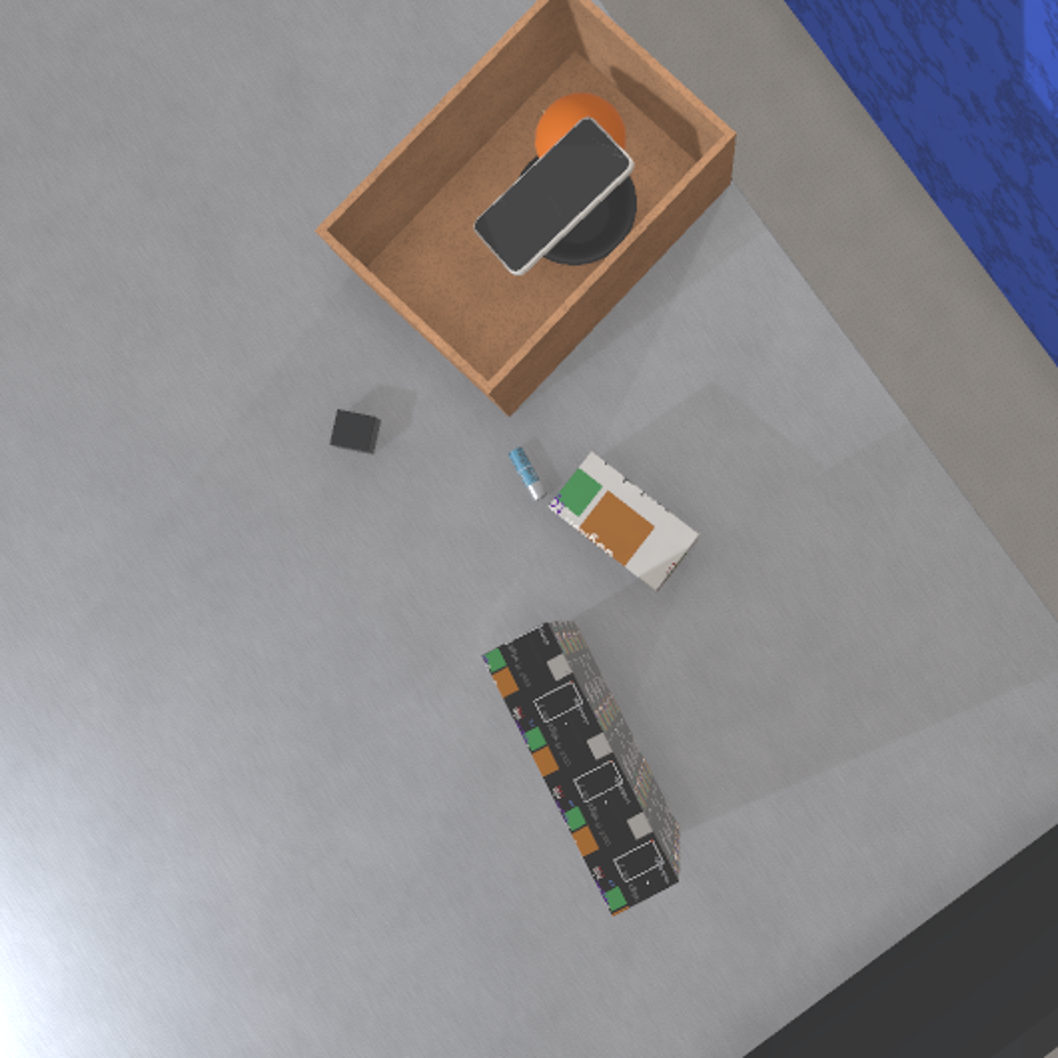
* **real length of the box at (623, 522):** 12 cm
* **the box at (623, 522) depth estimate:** 151 cm
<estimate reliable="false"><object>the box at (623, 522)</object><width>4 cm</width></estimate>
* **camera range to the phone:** 148 cm
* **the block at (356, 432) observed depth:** 156 cm
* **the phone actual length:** 14 cm
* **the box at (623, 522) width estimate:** 6 cm
